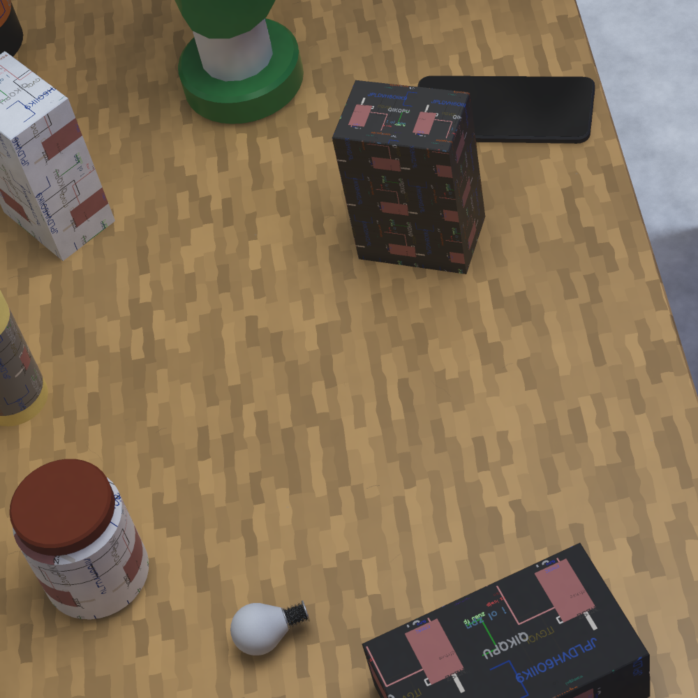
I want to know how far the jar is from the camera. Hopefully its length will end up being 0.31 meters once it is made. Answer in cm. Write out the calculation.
Actual size ~ 12.6 cm
Endpoints: (38, 468), (121, 609)
Size in pixels = sqrt((121 - 38)**2 + (609 - 468)**2) = 164 px
Focal length ~ 1720 px
Depth = focal length * actual size / size in pixels = 1720 * 12.6 / 164 = 132.1 cm
